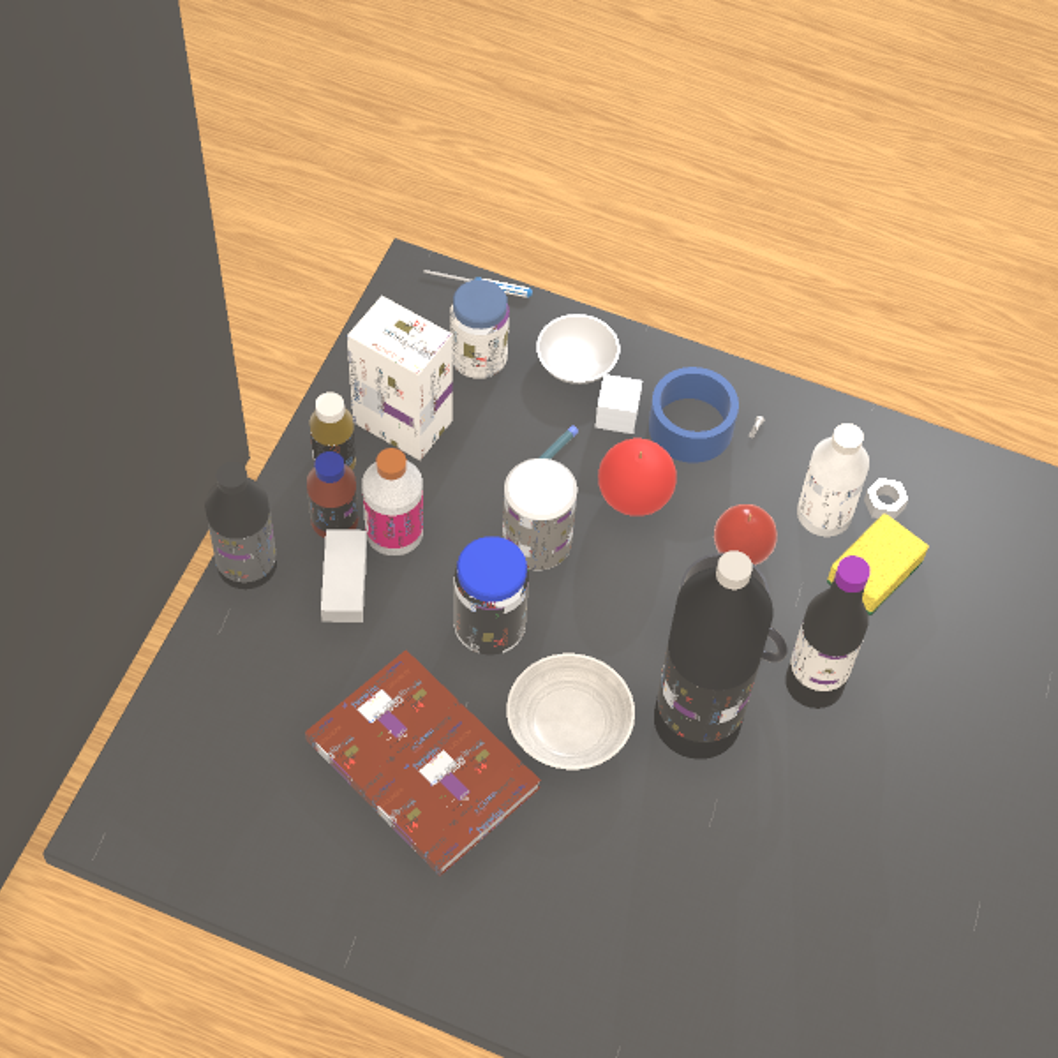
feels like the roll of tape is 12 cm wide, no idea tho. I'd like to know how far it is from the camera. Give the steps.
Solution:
True size ≈ 9.0 cm
Endpoints: (650, 406), (733, 423)
Apparent size = √((733 − 650)² + (423 − 406)²) = 85 px
Focal length ≈ 2010 px
Depth = focal length × true size ÷ apparent size = 2010 × 9.0 ÷ 85 = 212.8 cm
